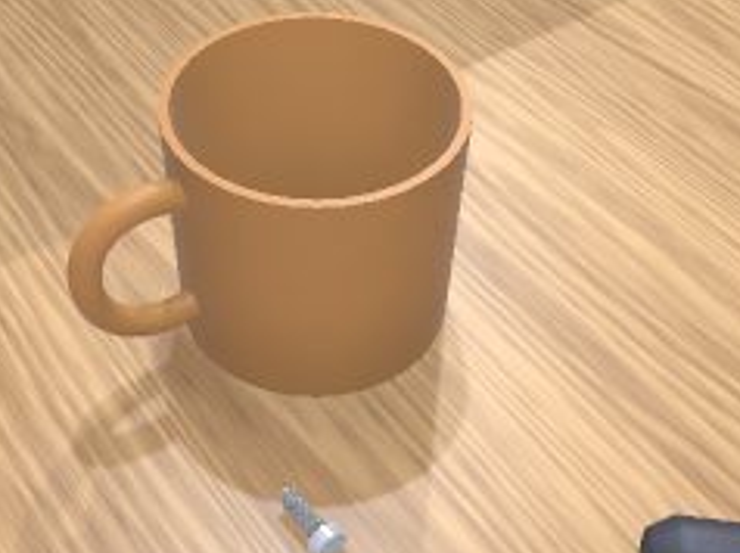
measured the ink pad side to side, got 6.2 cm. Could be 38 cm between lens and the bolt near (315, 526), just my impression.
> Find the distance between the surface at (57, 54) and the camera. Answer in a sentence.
The range from the camera to the surface at (57, 54) is 47 cm.
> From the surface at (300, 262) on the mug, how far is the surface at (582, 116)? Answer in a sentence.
A string stretched from the surface at (300, 262) on the mug to the surface at (582, 116) would measure 19.1 cm.
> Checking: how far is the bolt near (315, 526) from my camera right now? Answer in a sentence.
Measured from the camera, the bolt near (315, 526) is 30.6 cm away.
